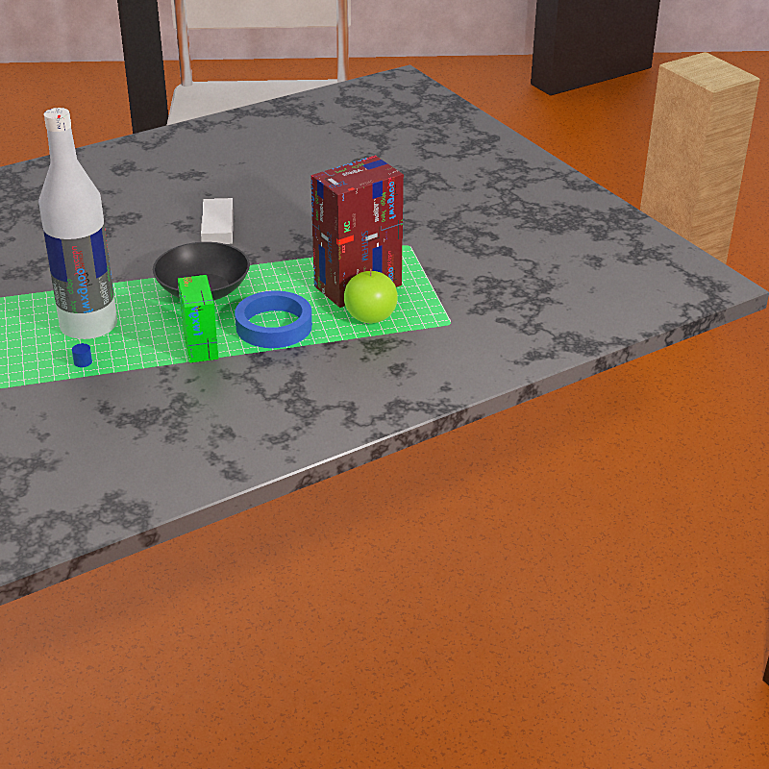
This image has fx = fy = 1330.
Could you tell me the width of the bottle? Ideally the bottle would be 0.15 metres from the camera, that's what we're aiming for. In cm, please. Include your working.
Depth ≈ 165.5 cm
Endpoints: (44, 228), (103, 218)
Size in the image = √((103 − 44)² + (228 − 218)²) = 60 px
Actual size = depth × size in the image ÷ focal length = 165.5 × 60 ÷ 1330 = 7.5 cm
